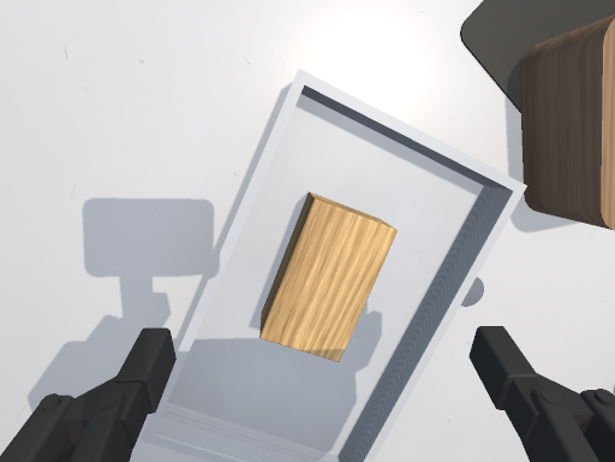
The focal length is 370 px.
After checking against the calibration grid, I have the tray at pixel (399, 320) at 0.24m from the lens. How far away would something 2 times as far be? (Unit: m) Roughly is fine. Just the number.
0.48
